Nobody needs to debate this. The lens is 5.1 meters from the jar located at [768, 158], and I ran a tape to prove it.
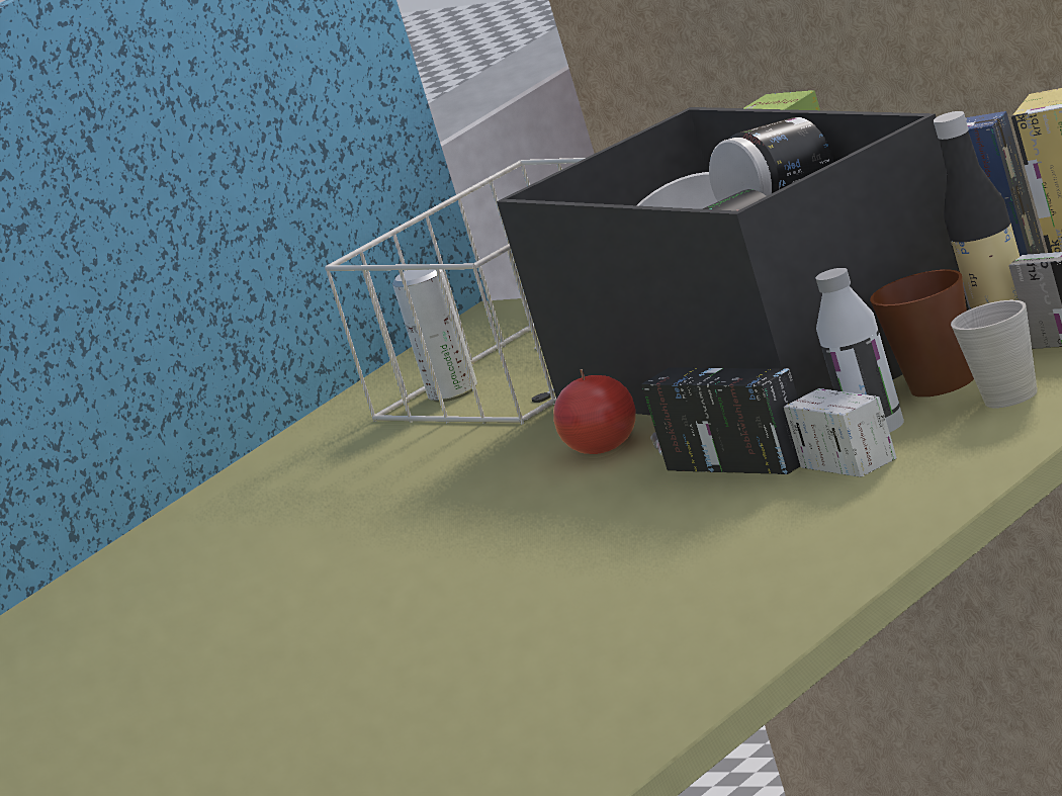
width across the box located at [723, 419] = 0.1 meters
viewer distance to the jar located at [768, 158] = 5.1 meters
